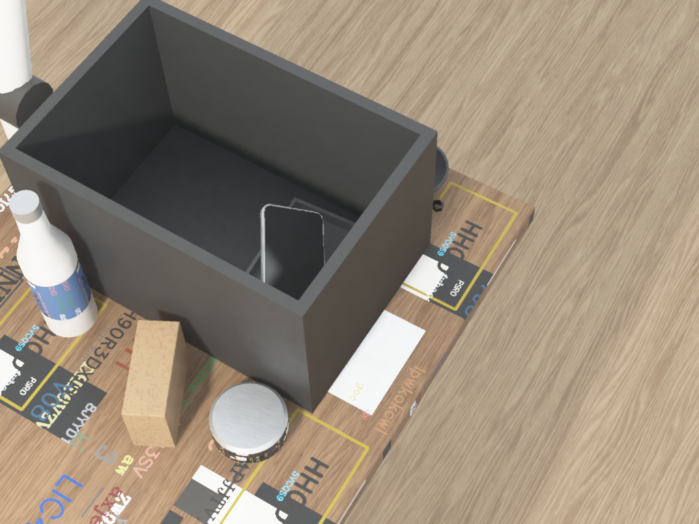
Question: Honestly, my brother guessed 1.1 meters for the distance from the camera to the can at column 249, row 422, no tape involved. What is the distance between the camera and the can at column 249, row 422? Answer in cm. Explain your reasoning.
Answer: Physical span: about 8.4 cm
Opposite edges: (211, 432), (287, 413)
Span in the image = sqrt((287 - 211)^2 + (432 - 413)^2) = 78 px
Focal length: about 1250 px
Distance = focal length * physical span / span in the image = 1250 * 8.4 / 78 = 134.6 cm
